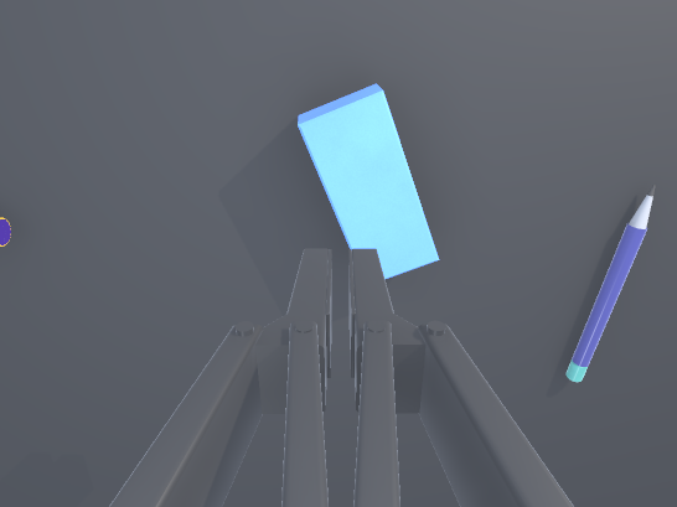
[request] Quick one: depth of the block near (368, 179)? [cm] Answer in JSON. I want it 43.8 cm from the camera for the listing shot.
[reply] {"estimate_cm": 21.2}
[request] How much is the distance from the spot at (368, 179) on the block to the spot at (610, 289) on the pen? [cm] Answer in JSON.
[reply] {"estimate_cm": 15.9}
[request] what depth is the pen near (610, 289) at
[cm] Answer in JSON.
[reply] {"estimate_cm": 26.5}
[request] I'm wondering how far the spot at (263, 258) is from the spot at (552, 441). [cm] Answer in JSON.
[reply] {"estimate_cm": 24.3}
